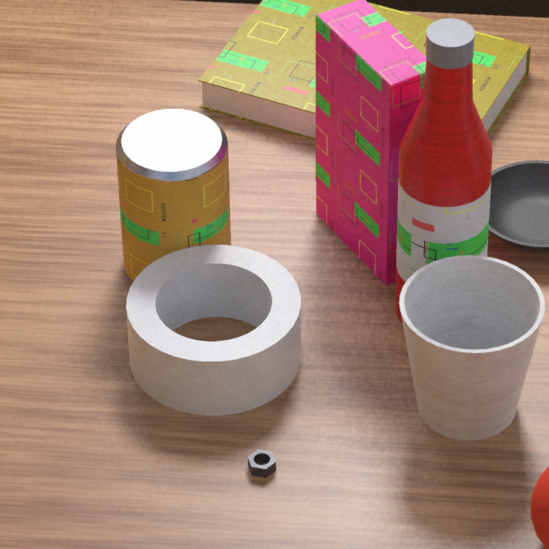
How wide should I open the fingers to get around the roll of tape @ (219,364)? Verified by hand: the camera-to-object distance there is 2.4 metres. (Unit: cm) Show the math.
Distance from the camera ≈ 240.0 cm (your figure)
Opposite edges: (127, 330), (300, 330)
Span in pixels = 300 − 127 = 173 px
Focal length ≈ 2670 px
Physical span = distance from the camera × span in pixels / focal length = 240.0 × 173 / 2670 = 15.6 cm
